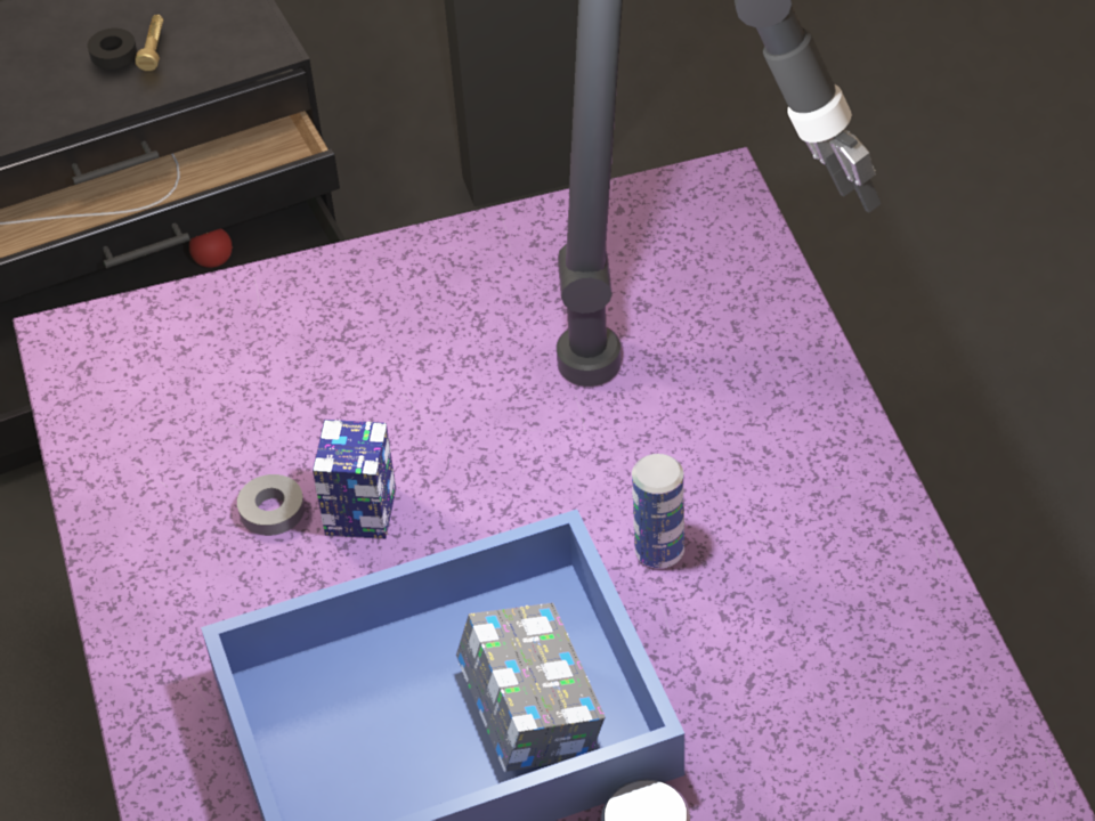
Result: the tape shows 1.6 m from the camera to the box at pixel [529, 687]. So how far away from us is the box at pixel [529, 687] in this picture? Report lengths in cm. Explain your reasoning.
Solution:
Distance from the camera ≈ 160.0 cm (from the question)
So the depth is 160.0 cm.
